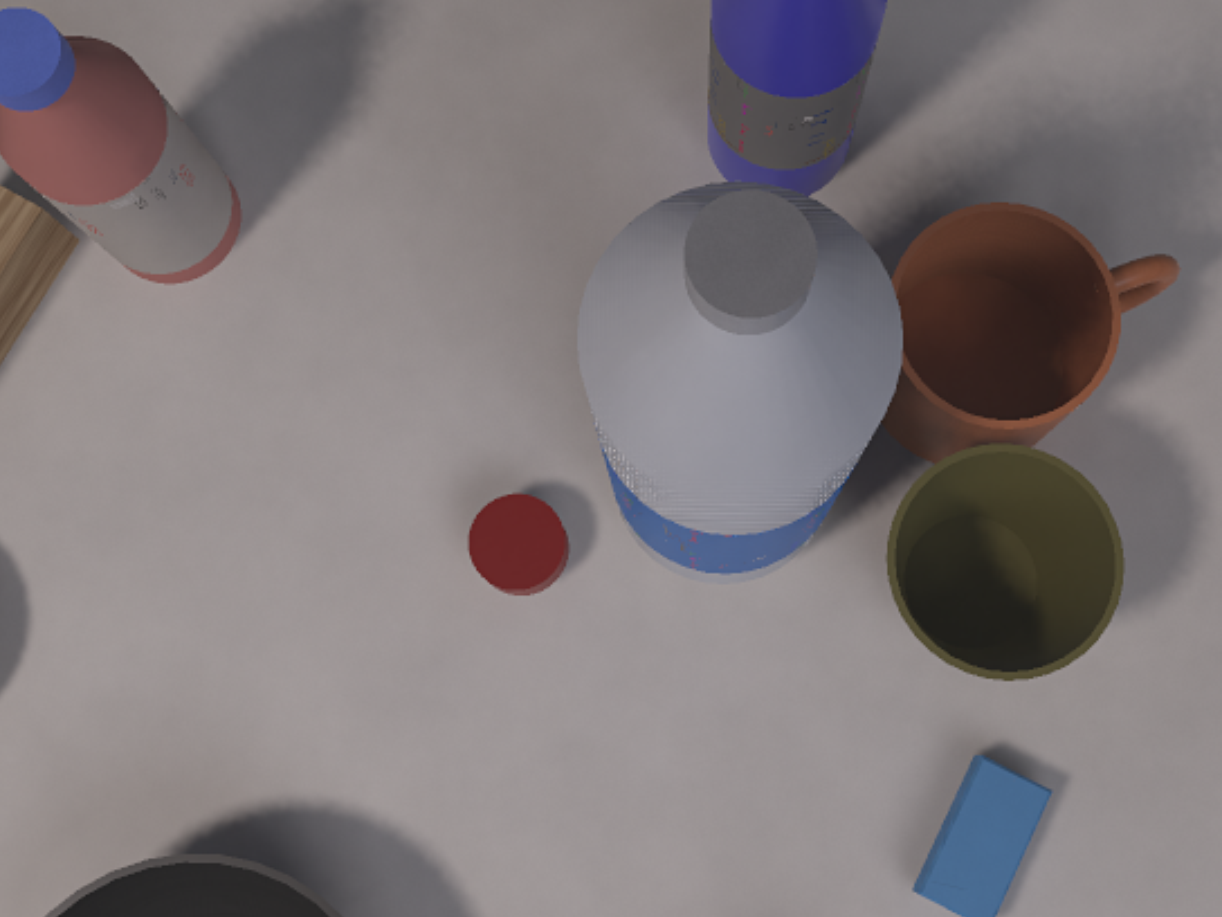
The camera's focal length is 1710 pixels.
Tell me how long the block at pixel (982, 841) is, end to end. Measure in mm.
roughly 57 mm
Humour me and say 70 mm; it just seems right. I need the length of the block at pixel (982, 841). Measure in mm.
roughly 57 mm
